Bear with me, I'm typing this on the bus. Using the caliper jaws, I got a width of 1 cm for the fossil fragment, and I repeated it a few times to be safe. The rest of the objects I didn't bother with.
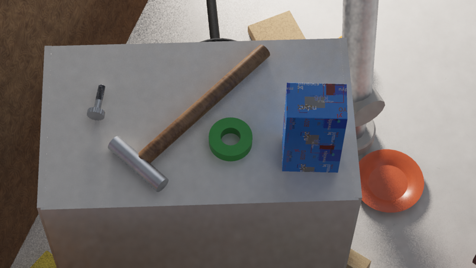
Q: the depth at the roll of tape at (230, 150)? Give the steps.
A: Physical size ≈ 6.9 cm
Edges: (208, 139), (252, 139)
Size in the image = 252 − 208 = 44 px
Focal length ≈ 1190 px
Depth = focal length × physical size / size in the image = 1190 × 6.9 / 44 = 186.6 cm
